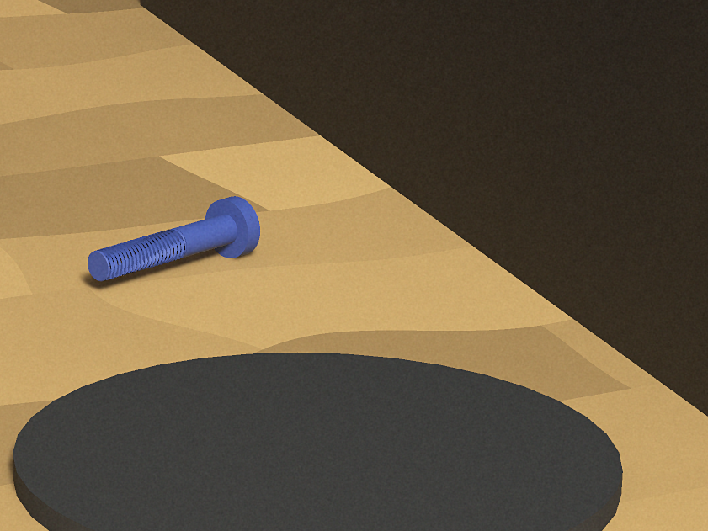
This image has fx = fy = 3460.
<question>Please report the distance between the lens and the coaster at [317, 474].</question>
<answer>541 mm</answer>
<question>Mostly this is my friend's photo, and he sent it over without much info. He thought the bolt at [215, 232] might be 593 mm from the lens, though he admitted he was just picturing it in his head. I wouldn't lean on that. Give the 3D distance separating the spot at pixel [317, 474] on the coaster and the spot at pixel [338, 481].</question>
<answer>4 mm</answer>
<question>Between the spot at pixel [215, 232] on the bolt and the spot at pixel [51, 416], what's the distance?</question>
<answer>97 mm</answer>
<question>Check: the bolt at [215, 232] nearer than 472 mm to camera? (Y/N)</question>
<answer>N</answer>
